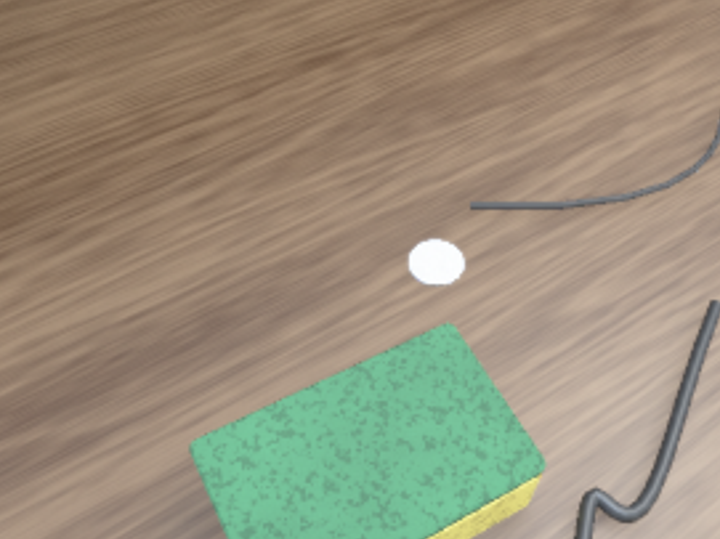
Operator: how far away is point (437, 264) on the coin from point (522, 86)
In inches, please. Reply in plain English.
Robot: Approximately 5.3 in.
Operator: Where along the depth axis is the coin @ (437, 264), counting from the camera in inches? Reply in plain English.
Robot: It's 13.1 in away.
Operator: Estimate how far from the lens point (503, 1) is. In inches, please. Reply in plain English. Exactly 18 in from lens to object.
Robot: 18 in.
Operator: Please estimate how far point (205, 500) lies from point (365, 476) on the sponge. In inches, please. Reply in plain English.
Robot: 2.9 in
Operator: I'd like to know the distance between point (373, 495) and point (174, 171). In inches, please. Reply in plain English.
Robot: I get 8.4 in.
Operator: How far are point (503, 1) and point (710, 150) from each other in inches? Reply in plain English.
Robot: It comes to 6.5 in.
